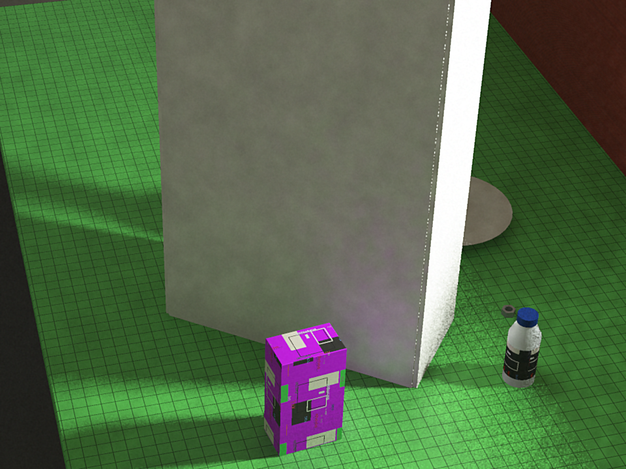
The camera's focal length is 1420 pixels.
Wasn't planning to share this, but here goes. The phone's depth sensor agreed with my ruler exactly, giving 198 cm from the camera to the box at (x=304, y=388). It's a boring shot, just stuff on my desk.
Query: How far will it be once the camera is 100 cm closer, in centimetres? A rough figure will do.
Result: That would be 98 cm.
